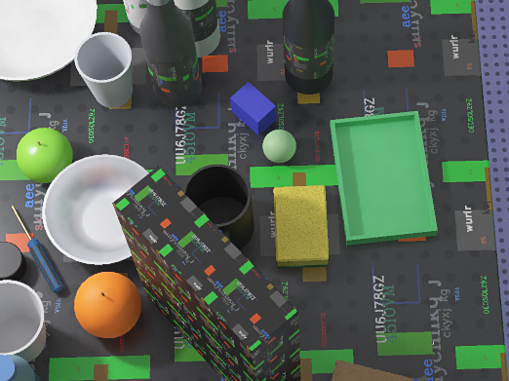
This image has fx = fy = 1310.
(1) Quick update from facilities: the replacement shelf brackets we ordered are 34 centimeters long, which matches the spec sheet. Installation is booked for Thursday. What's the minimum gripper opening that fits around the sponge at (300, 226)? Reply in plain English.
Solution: Something like 6 centimeters.
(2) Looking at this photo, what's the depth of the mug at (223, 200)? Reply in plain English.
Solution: Its depth is about 156 centimeters.
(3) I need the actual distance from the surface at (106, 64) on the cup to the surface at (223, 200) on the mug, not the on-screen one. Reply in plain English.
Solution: approx 22 centimeters
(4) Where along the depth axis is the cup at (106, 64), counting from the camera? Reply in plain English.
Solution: Depth: 160 centimeters.
